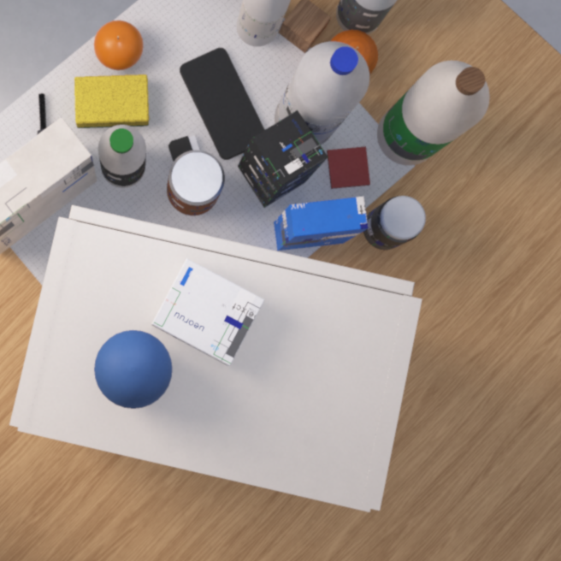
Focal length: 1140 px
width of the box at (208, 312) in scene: 8.3cm.
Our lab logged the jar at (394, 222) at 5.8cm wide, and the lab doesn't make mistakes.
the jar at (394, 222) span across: 5.8cm.
